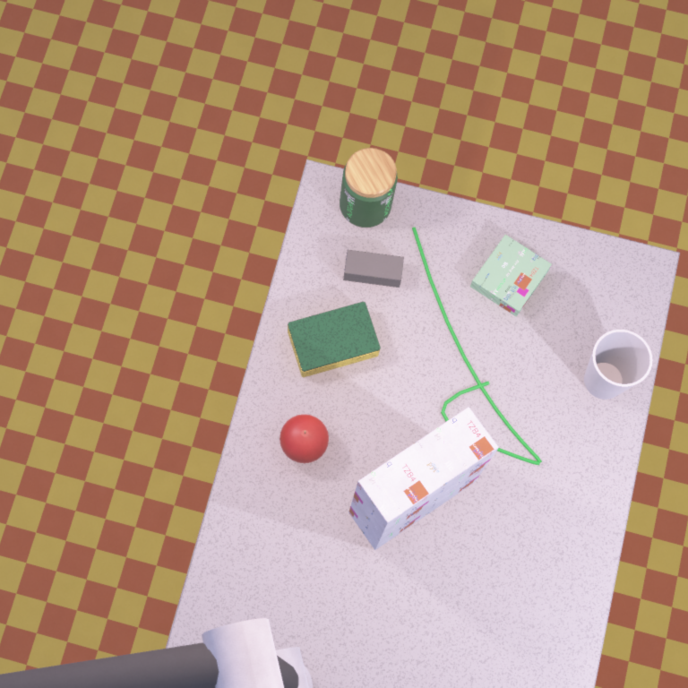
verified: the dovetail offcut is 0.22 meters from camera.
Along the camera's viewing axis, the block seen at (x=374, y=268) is 1.95 meters out.
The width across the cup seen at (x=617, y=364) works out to 0.1 meters.
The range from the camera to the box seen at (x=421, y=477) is 1.69 meters.
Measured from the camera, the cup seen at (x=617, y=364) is 1.93 meters away.
